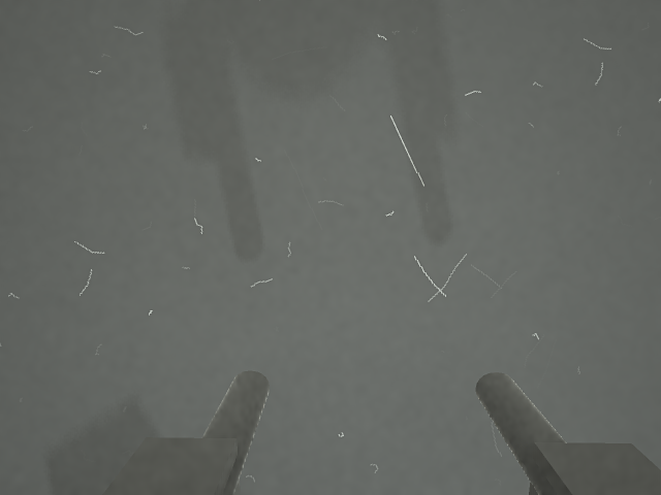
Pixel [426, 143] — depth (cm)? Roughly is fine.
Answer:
18
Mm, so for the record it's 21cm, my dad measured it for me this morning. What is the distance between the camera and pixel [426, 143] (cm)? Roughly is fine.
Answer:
21
